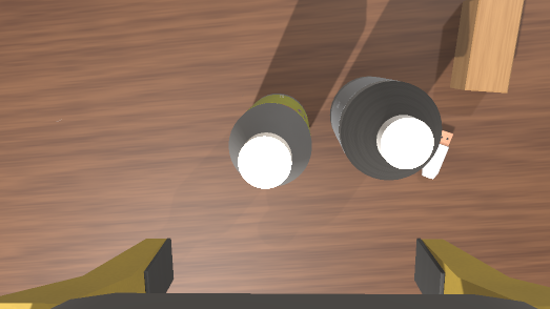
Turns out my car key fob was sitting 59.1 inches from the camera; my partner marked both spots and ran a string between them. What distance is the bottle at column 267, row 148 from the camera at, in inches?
around 9.5 inches
